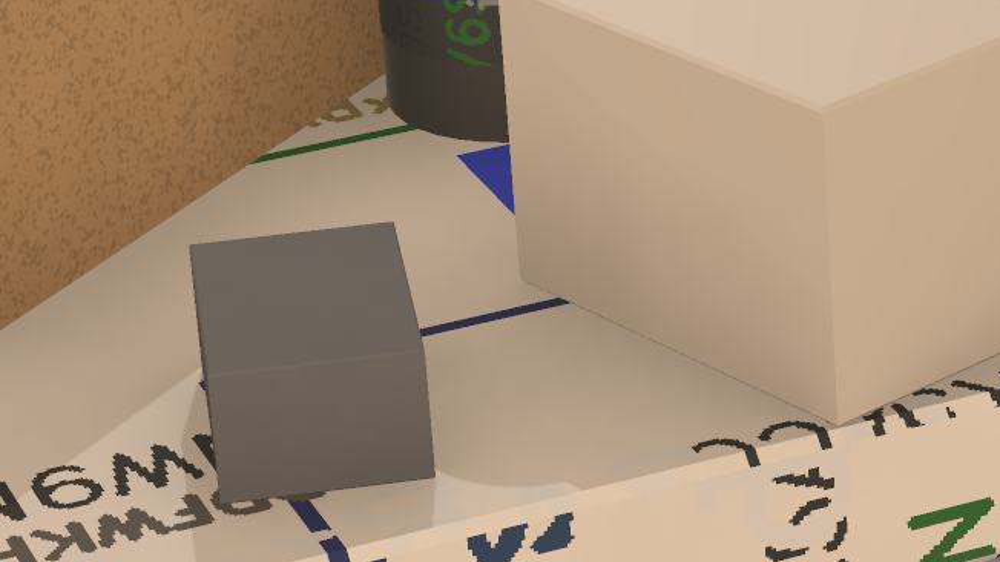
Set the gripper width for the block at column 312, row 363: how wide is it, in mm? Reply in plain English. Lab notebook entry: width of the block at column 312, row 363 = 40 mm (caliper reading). 40 mm wide.
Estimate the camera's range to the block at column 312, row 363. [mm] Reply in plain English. The depth is 855 mm.
